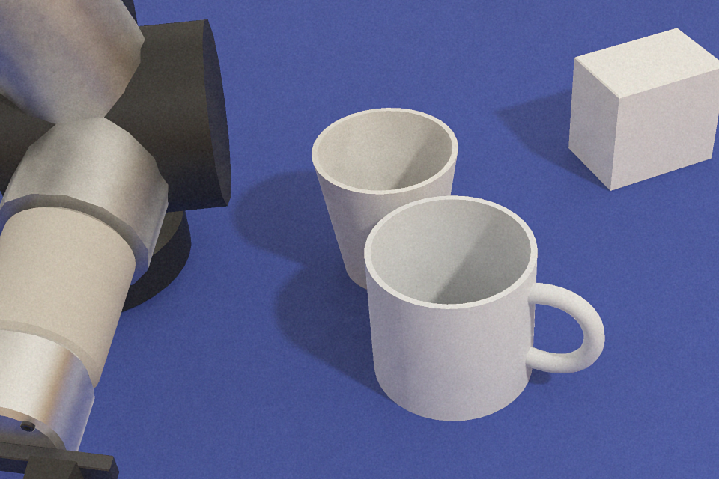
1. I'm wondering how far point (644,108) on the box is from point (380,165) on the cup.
15.9 centimeters
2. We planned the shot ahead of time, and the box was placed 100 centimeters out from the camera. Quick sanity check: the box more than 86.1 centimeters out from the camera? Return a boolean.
True
